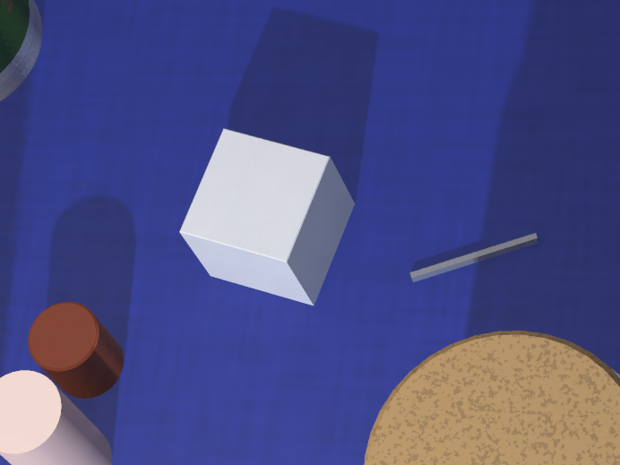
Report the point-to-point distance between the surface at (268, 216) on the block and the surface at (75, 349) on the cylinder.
Roughly 0.081 m in a straight line.

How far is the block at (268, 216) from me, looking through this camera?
0.805 m from the camera.

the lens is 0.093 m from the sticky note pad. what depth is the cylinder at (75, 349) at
About 0.814 m from the camera.

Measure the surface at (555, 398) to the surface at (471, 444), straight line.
Around 0.027 m, point to point.

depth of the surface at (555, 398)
Around 0.673 m.

